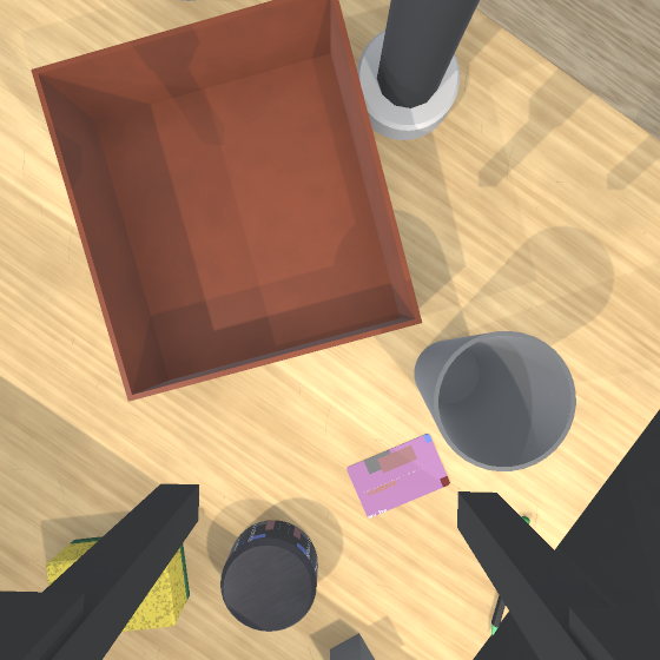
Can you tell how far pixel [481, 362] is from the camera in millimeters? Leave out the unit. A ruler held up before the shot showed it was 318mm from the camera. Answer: 318
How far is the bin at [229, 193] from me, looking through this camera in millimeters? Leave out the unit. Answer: 323
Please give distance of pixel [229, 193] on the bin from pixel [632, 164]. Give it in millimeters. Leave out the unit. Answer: 371
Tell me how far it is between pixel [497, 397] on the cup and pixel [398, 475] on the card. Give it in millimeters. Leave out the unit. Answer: 119
